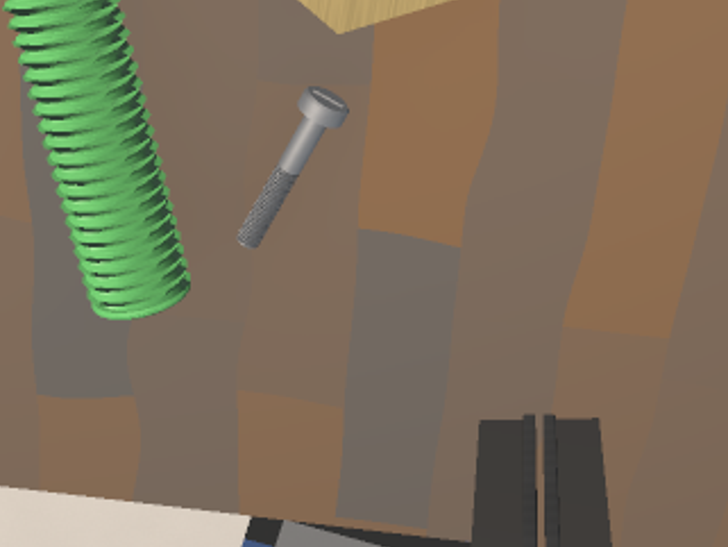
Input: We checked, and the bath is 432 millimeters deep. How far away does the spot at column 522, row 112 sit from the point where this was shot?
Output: Approximately 219 millimeters
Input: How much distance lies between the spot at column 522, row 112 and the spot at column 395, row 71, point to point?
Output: Approximately 26 millimeters
